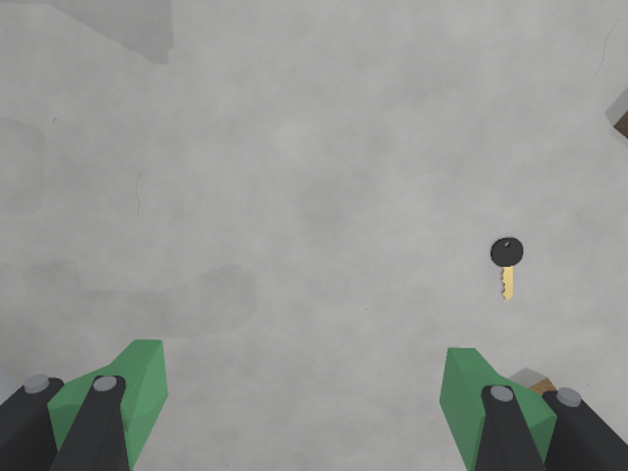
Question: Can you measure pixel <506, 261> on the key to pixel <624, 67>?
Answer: 14.5 cm.

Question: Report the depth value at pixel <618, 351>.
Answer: 34.8 cm.

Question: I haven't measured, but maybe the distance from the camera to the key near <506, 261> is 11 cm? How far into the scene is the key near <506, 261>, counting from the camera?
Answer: 31.8 cm.

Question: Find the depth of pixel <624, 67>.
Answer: 27.4 cm.

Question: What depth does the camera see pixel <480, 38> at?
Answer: 26.9 cm.

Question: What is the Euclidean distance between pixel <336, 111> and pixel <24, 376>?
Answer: 34 cm.

